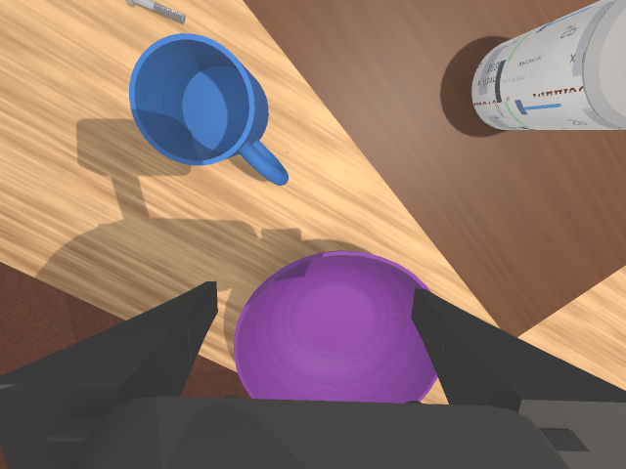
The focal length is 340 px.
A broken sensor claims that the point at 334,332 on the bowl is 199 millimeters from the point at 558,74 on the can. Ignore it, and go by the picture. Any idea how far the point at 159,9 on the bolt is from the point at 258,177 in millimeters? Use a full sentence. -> The distance from the point at 159,9 on the bolt to the point at 258,177 is 138 millimeters.
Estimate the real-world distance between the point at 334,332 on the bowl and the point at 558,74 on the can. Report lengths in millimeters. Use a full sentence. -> Between the point at 334,332 on the bowl and the point at 558,74 on the can, the distance is 259 millimeters.
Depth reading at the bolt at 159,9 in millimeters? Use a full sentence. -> Measured from the camera, the bolt at 159,9 is 247 millimeters away.
